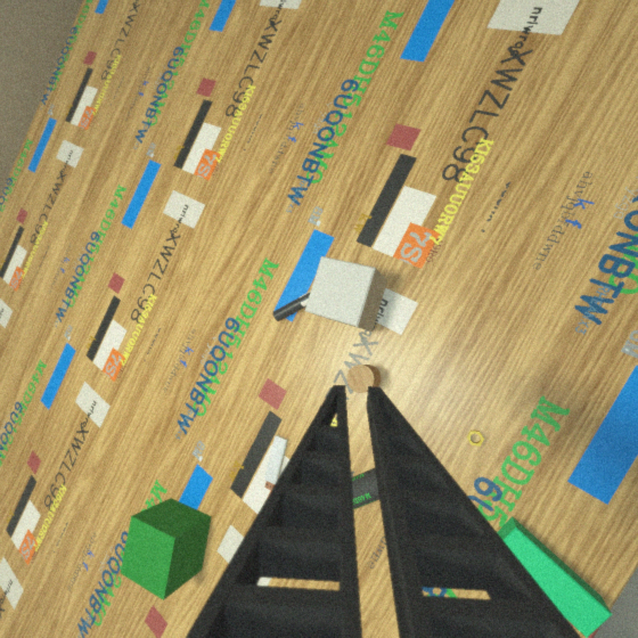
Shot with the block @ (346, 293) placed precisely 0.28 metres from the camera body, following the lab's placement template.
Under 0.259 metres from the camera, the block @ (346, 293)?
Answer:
No
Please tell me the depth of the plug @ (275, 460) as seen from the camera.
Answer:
~0.334 metres
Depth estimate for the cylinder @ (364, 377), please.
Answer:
~0.288 metres
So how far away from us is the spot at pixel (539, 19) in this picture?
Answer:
~0.296 metres
